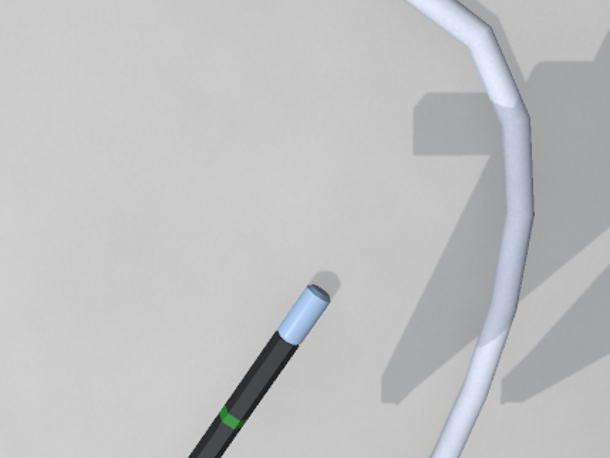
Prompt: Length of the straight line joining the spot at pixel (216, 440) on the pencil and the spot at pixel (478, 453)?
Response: 6.8 centimetres.

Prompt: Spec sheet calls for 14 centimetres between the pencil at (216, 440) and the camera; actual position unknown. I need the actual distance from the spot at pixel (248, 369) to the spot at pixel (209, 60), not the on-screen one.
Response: 7.6 centimetres.

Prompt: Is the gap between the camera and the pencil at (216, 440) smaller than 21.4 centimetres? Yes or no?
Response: Yes.

